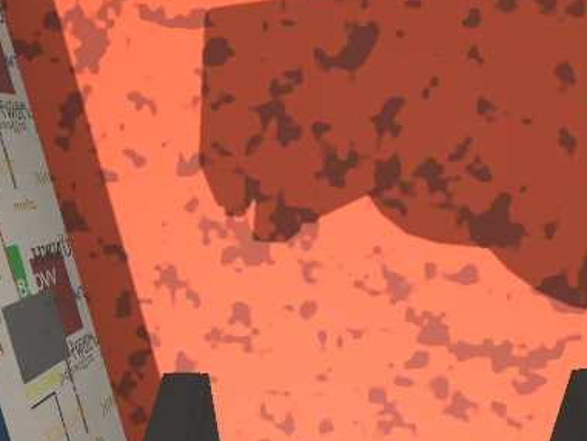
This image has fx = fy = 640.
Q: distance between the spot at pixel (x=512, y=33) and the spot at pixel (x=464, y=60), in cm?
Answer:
approximately 1.2 centimeters
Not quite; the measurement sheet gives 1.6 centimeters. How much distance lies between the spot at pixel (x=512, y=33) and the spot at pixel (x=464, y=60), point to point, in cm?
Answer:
1.6 centimeters
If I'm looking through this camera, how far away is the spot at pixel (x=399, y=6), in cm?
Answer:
approximately 19.3 centimeters
